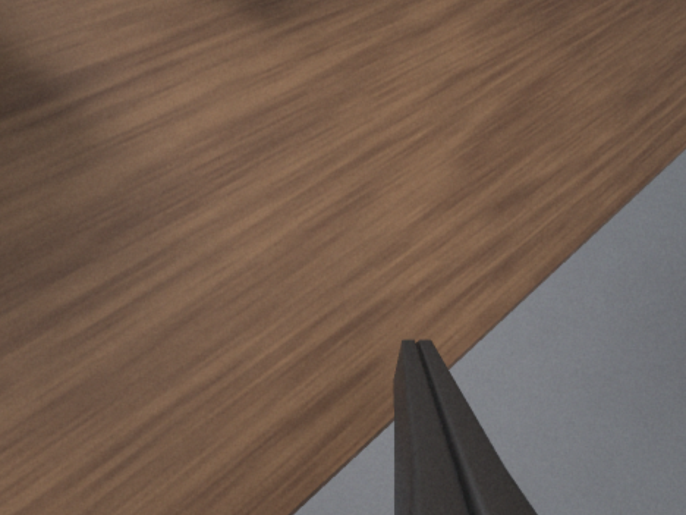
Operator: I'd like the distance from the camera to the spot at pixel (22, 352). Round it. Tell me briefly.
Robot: About 3 in.
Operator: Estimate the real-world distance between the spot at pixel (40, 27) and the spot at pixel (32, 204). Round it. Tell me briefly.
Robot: Around 2 in.
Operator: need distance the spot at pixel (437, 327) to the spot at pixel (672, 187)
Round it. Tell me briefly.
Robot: 78 in
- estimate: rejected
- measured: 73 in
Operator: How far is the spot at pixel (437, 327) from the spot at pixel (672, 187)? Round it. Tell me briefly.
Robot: It comes to 73 in.
